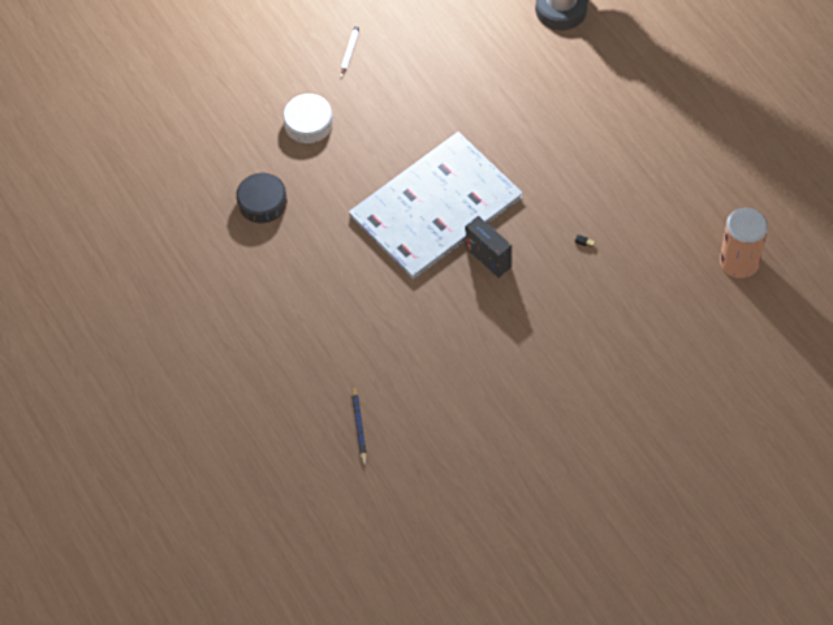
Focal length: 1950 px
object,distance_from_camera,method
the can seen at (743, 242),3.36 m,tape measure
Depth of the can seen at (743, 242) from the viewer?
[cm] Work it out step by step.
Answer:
Distance from the camera = 336.0 cm (given)
No estimate is needed, so the answer is 336.0 cm.
